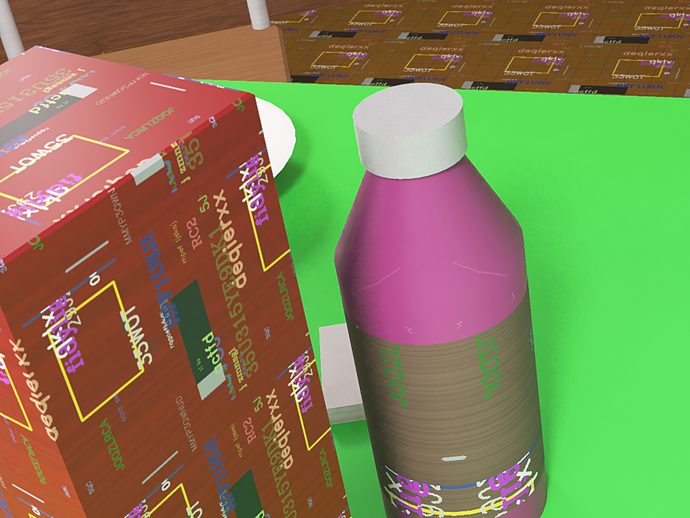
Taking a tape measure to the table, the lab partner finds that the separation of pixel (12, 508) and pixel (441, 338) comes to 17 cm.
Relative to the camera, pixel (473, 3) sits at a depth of 394 cm.
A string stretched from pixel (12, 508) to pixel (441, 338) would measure 17 cm.
